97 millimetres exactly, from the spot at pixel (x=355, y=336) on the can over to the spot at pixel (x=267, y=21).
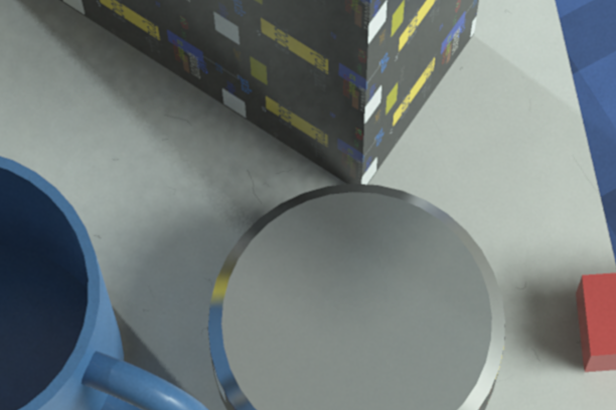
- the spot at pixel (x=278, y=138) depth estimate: 757 millimetres.
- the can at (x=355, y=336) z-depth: 704 millimetres.
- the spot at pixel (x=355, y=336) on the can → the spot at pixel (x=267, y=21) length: 97 millimetres.
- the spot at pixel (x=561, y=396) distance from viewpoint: 735 millimetres.
